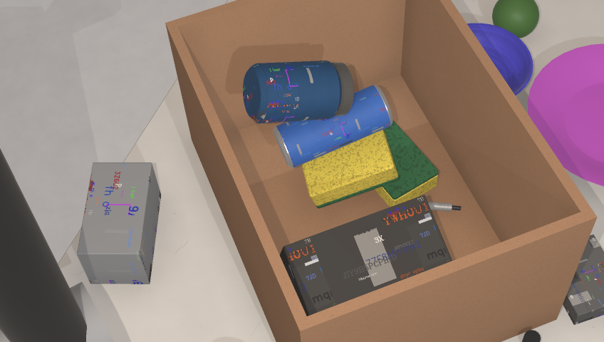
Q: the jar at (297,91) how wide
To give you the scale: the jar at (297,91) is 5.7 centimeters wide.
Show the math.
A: Physical size ≈ 5.7 cm (as stated)
There's nothing to calculate: the width is 5.7 cm.
